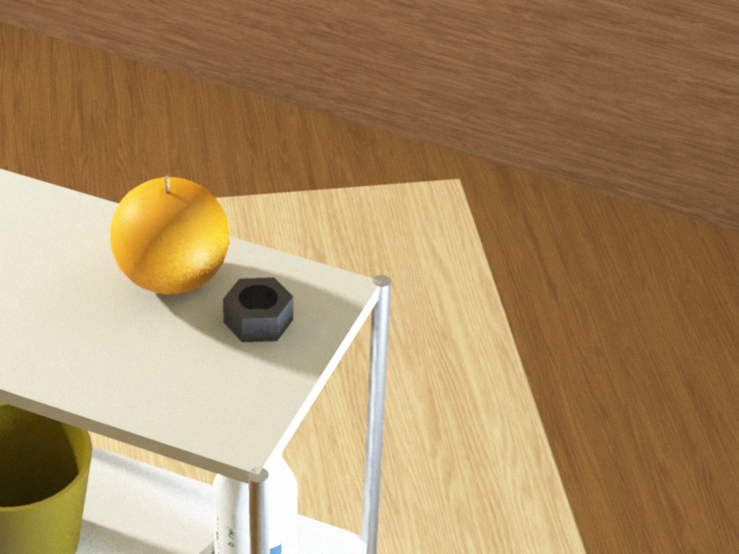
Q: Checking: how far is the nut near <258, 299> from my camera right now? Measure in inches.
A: 38.2 inches
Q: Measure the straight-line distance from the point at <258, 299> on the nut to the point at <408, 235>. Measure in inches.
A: 42.5 inches
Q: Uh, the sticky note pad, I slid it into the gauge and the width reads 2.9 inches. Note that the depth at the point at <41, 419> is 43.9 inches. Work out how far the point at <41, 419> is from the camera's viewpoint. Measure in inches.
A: 43.9 inches
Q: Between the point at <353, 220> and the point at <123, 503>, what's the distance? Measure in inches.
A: 37.5 inches
